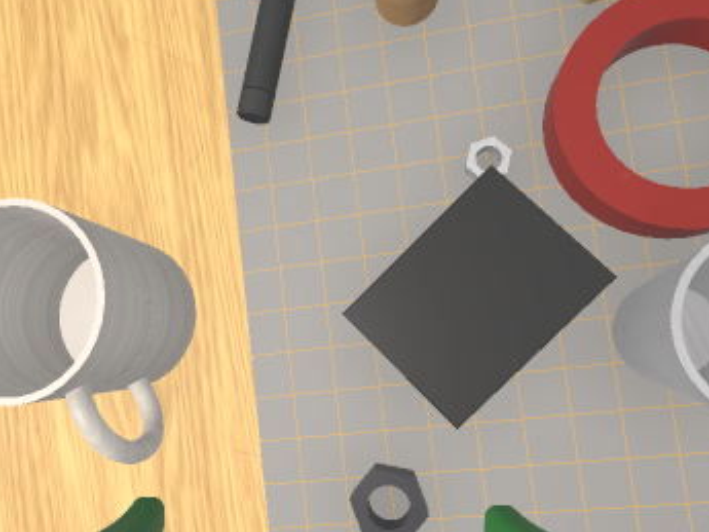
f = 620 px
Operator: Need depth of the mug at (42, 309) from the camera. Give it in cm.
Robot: 30.6 centimeters
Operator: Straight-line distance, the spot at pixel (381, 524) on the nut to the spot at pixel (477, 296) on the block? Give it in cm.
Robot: 13.1 centimeters
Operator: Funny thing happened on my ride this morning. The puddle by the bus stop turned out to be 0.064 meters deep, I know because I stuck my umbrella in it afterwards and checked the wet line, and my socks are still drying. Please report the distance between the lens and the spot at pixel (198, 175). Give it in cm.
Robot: 33 centimeters
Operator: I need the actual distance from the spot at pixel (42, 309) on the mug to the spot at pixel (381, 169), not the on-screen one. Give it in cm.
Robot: 19 centimeters
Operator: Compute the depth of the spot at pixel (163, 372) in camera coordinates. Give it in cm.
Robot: 30.9 centimeters
